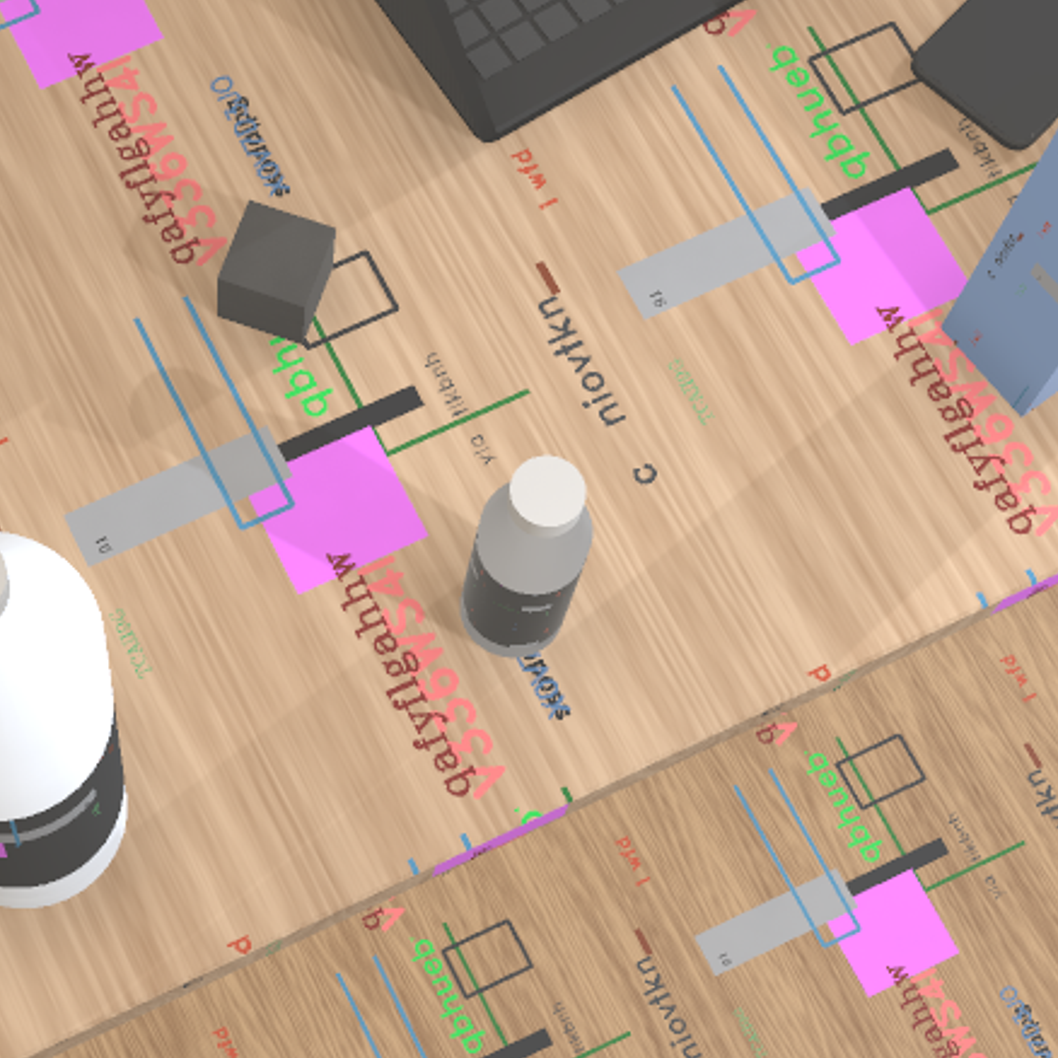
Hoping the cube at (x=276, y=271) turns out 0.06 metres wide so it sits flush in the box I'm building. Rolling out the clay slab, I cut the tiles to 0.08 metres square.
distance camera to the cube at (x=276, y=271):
1.24 metres
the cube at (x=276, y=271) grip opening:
0.04 metres
